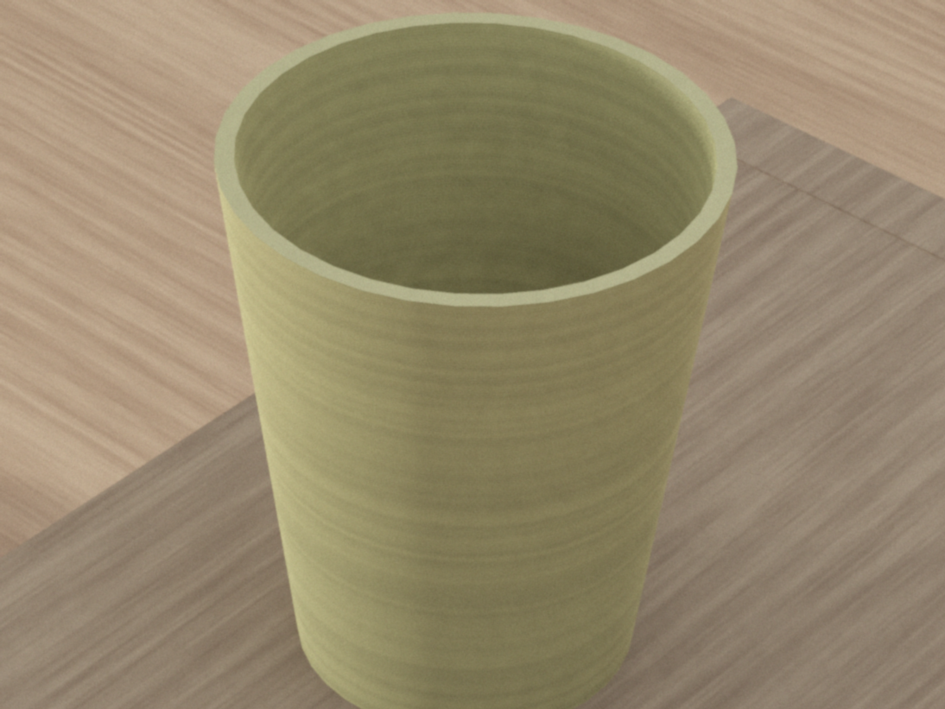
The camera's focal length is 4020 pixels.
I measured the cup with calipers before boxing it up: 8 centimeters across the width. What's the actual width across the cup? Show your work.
True size = 8.0 cm (as stated)
So the width is 8.0 cm.
